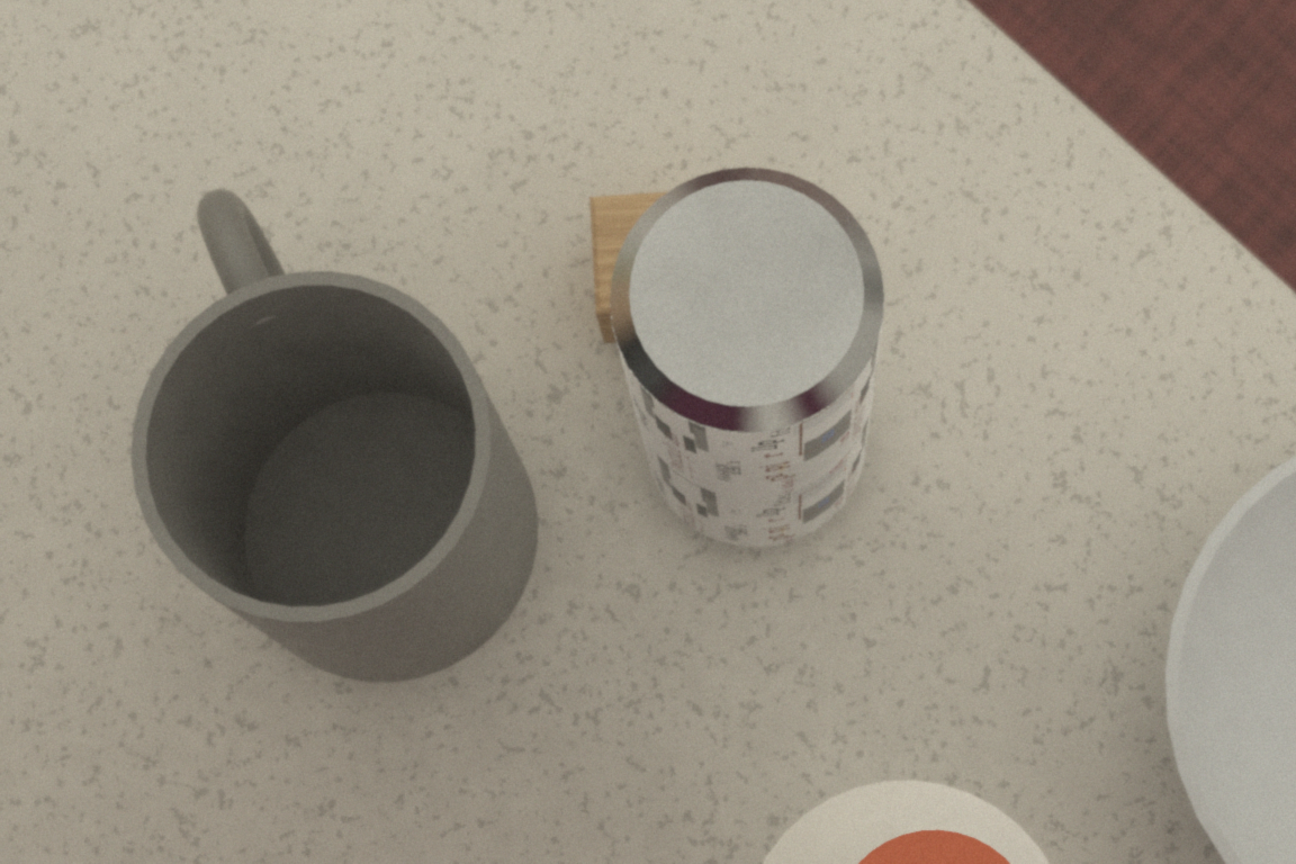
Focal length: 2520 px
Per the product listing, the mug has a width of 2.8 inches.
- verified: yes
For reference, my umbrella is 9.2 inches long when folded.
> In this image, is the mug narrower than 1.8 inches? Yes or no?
No.
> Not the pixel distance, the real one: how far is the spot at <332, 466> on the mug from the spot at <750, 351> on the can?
About 6.4 inches.
